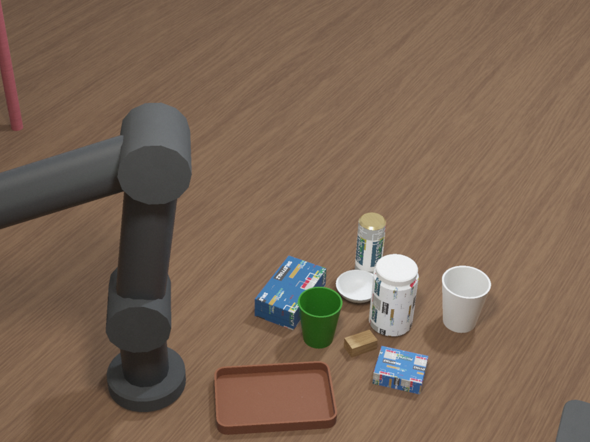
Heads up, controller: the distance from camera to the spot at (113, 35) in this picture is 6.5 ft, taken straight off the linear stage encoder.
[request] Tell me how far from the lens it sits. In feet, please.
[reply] 6.5 ft
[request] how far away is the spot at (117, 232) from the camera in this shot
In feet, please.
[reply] 4.9 ft
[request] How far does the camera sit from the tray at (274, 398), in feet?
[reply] 4 ft
